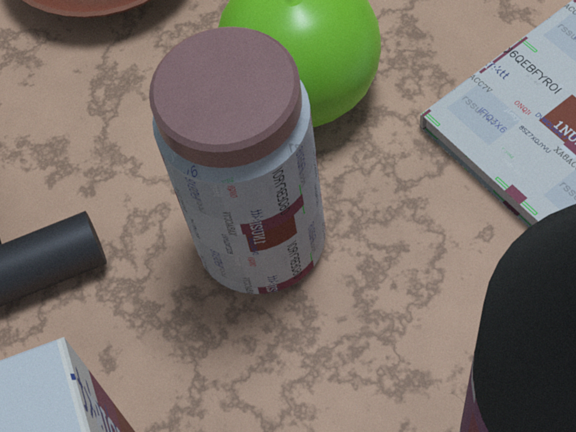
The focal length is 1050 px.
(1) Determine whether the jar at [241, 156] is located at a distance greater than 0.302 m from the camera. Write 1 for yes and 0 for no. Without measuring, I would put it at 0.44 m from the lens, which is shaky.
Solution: 1
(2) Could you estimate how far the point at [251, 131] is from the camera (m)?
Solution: Roughly 0.374 m
